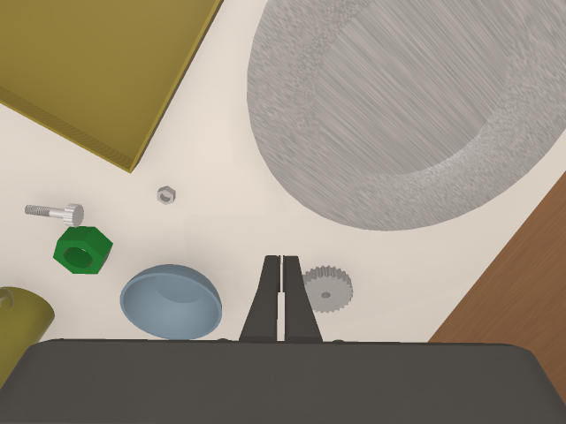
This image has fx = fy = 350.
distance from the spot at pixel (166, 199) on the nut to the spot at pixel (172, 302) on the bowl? roughly 12.5 centimeters
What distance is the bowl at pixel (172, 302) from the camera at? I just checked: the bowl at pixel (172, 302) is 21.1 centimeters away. 21.1 centimeters
